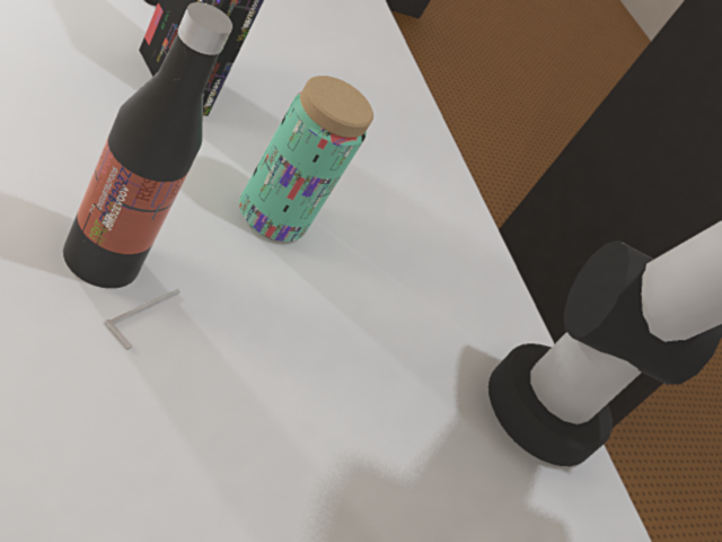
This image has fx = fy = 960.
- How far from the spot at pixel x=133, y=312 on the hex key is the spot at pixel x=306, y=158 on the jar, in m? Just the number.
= 0.189
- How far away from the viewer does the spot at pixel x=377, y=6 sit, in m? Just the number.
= 1.272
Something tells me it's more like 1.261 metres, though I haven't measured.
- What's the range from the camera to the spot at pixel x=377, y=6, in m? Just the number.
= 1.272
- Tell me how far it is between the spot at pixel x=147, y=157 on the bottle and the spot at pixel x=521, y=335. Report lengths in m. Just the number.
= 0.442
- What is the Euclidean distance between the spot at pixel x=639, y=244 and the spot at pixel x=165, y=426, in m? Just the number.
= 1.788
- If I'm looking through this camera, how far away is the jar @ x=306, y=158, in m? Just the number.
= 0.787
